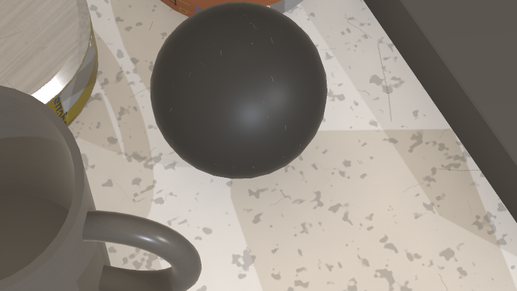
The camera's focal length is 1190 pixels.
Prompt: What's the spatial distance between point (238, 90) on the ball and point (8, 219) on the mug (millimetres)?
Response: Estimated: 108 mm.

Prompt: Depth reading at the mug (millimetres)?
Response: Depth: 455 mm.

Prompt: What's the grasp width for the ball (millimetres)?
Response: I'd estimate 65 mm.

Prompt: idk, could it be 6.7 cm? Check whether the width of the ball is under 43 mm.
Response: no

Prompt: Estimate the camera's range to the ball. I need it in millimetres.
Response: 417 mm.

